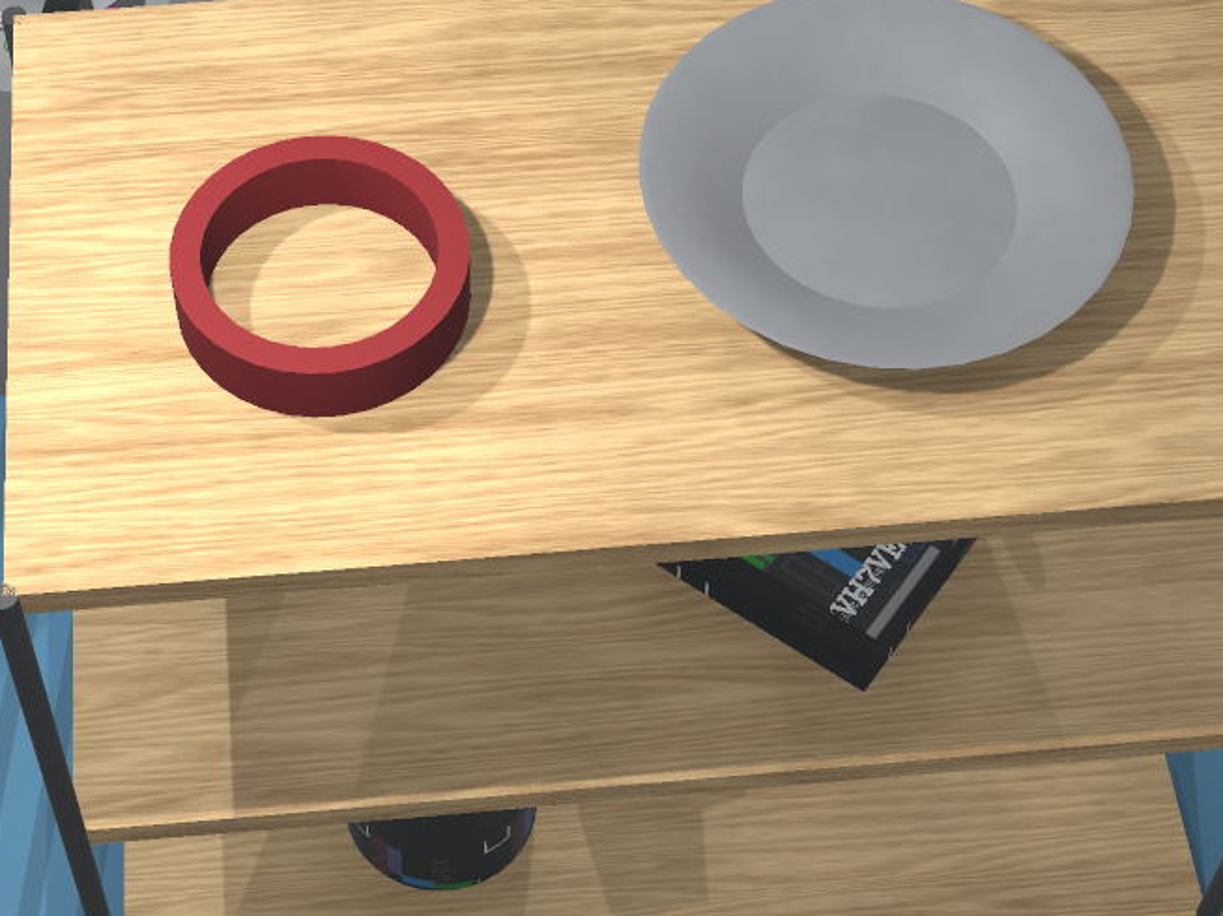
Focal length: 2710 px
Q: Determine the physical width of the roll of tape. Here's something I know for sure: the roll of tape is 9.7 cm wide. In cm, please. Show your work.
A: True size = 9.7 cm (as stated)
Answer: 9.7 cm
